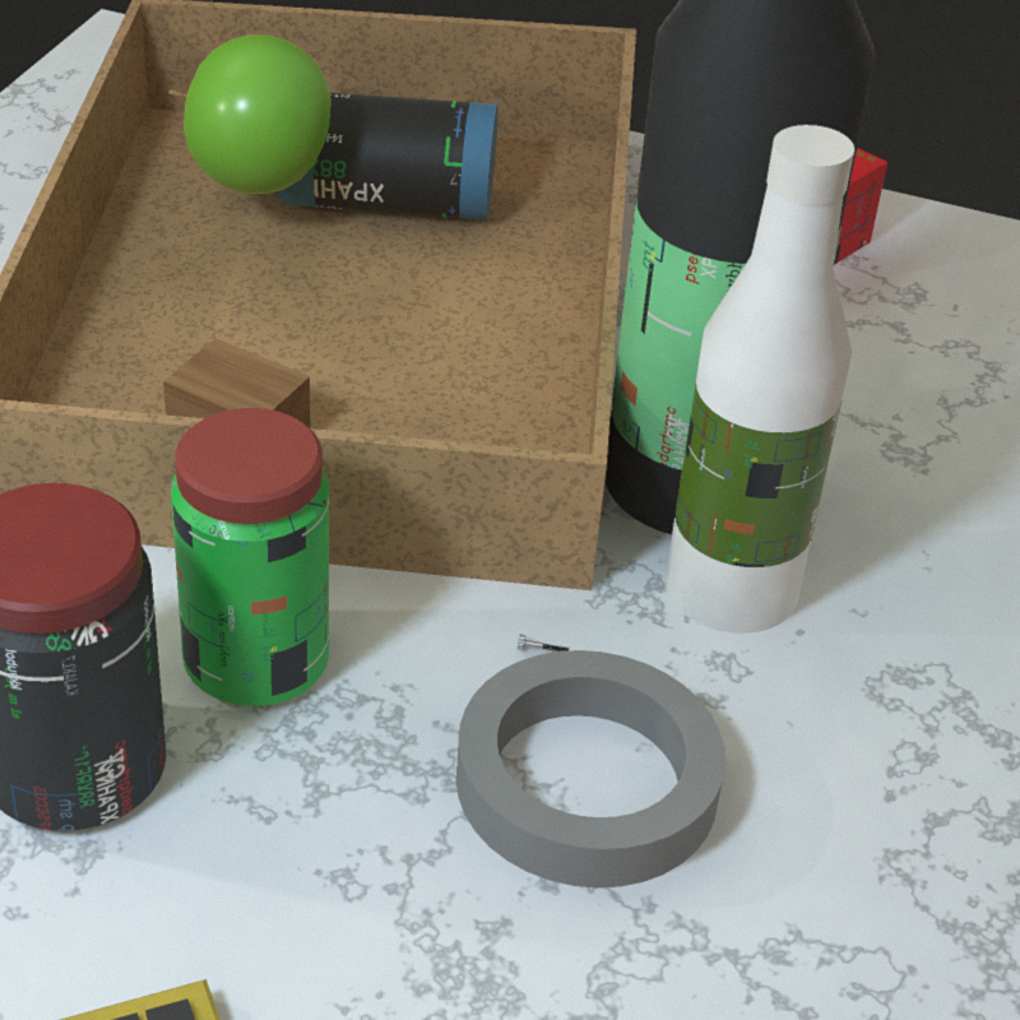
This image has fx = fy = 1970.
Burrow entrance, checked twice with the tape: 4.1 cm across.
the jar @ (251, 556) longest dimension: 12.9 cm.
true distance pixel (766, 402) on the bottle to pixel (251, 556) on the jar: 21.7 cm.
